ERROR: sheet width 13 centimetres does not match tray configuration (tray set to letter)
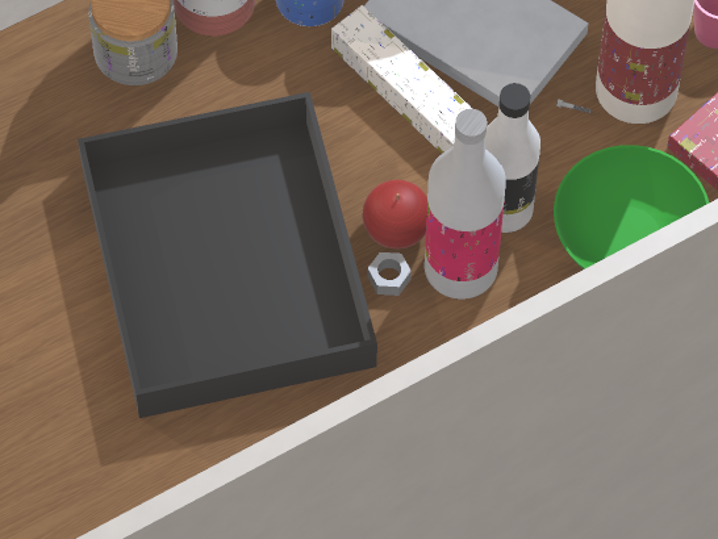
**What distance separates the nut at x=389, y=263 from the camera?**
330 centimetres.

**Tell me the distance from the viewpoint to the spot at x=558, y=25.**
Depth: 341 centimetres.

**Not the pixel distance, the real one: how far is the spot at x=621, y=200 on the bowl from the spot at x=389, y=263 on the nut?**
Roughly 25 centimetres.

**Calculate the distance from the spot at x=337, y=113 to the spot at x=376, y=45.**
8 centimetres or so.

